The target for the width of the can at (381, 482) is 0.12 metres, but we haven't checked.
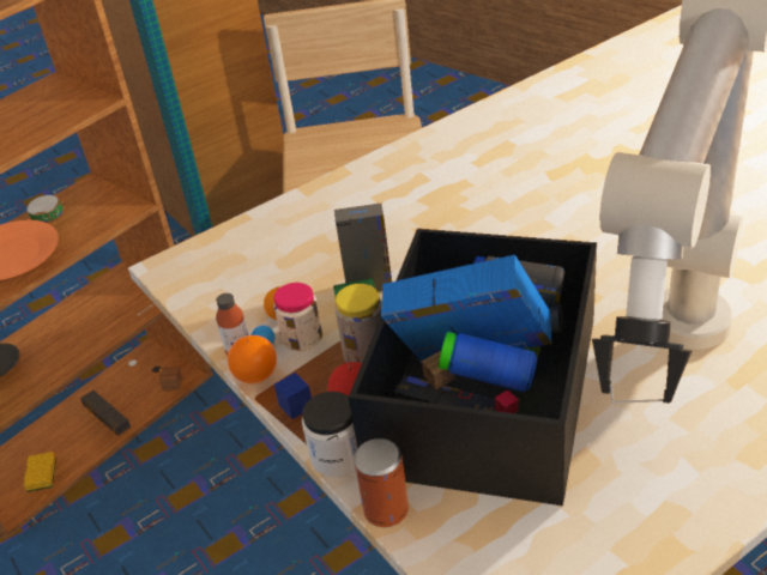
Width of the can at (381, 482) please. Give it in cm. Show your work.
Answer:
Distance from the camera ≈ 134.5 cm
Opposite edges: (358, 487), (404, 478)
Size in the image = √((404 − 358)² + (487 − 478)²) = 47 px
Focal length ≈ 980 px
Physical size = distance from the camera × size in the image / focal length = 134.5 × 47 / 980 = 6.5 cm
